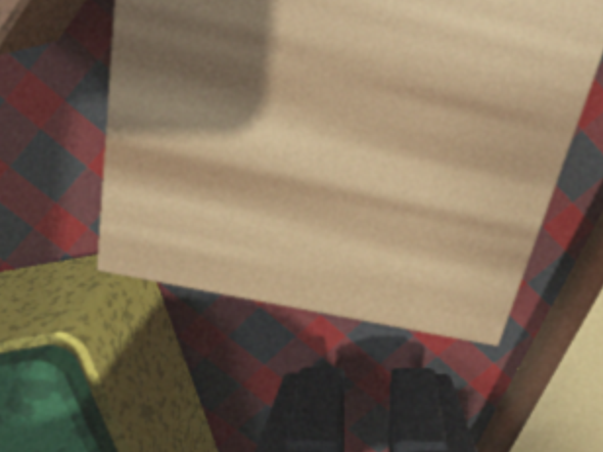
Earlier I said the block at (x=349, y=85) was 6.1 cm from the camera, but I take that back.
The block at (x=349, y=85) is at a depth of 7 cm.
